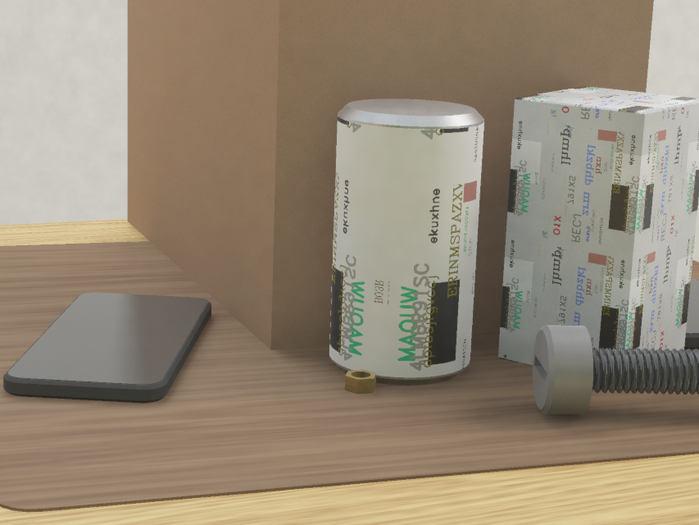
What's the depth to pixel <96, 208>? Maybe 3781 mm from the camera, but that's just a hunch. 4057 mm
